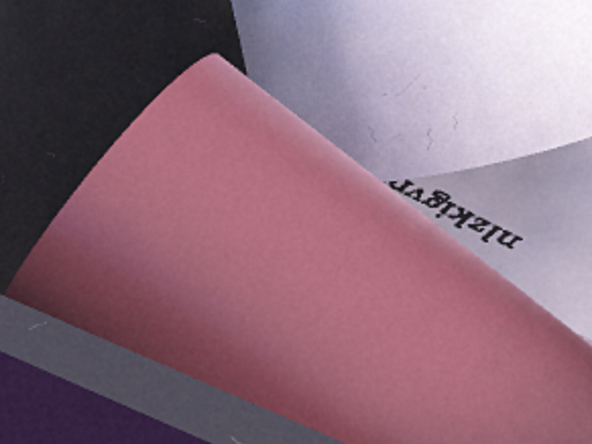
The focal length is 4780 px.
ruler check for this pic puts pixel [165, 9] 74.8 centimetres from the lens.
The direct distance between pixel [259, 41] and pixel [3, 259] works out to 7.3 centimetres.
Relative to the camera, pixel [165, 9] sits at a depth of 74.8 centimetres.
